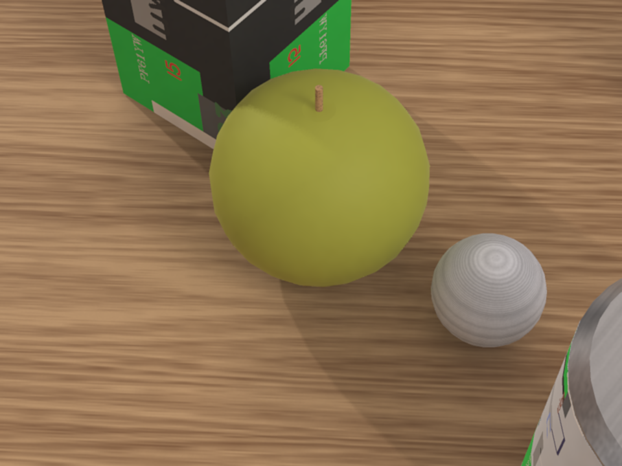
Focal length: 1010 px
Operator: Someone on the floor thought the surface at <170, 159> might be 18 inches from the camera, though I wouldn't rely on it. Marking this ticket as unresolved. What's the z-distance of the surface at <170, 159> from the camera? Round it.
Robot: Around 16 inches.
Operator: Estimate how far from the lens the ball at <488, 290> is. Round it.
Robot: The ball at <488, 290> sits about 13 inches away.
